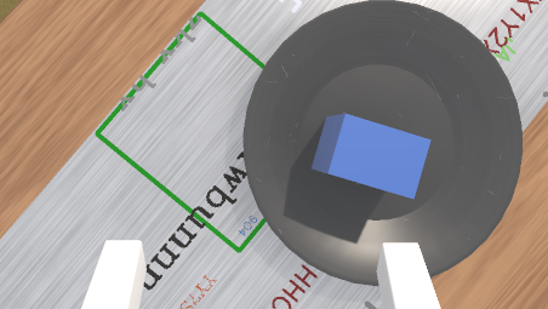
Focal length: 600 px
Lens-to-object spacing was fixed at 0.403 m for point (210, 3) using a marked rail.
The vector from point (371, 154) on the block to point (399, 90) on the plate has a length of 0.079 m.
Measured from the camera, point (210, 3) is 0.403 m away.
